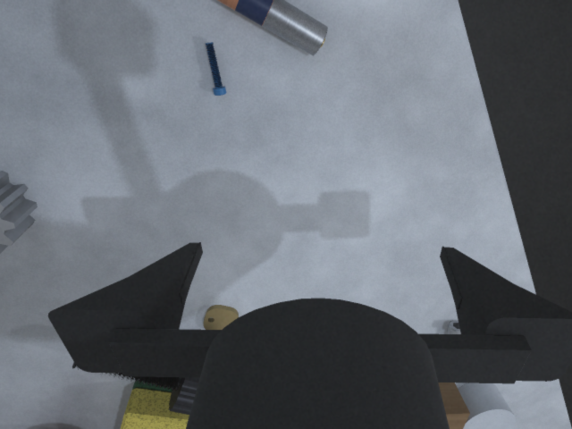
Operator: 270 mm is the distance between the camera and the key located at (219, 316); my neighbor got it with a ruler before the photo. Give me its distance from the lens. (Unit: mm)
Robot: 270
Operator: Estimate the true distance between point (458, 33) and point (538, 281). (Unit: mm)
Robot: 1331
